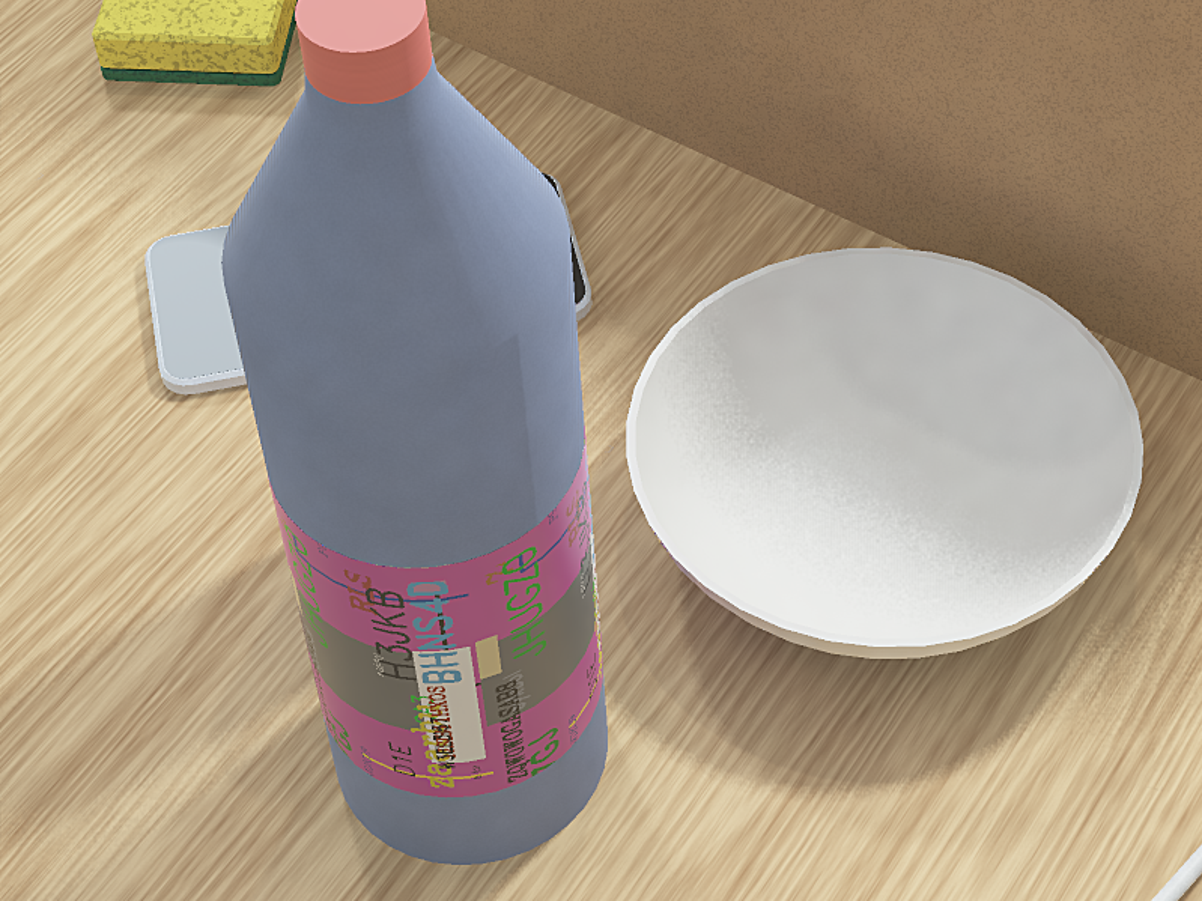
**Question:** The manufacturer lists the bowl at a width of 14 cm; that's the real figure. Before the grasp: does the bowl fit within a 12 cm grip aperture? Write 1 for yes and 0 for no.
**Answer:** 0

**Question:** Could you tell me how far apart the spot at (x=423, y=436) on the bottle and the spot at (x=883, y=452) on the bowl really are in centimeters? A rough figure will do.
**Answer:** 24 cm

